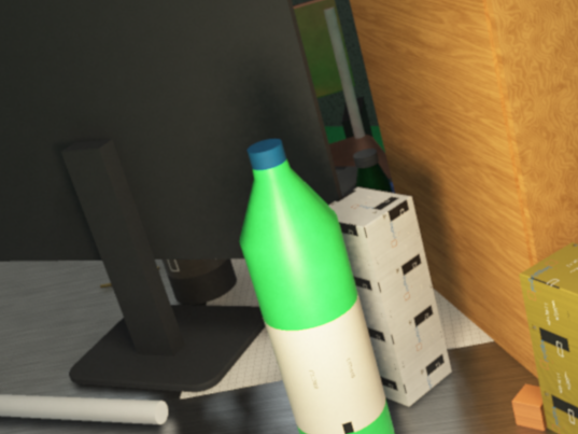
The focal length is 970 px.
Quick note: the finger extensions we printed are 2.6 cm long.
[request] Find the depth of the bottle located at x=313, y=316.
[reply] Approx. 83.2 cm.
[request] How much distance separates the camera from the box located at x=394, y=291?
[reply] Approx. 92.2 cm.
